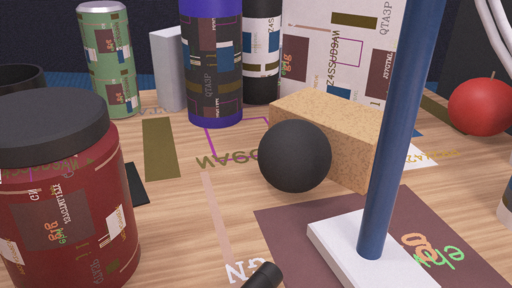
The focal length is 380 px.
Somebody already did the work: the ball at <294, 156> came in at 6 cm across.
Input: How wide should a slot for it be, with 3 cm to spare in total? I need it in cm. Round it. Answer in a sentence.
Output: That would be 9 cm.
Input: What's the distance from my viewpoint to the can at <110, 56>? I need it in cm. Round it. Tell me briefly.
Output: 40 cm.
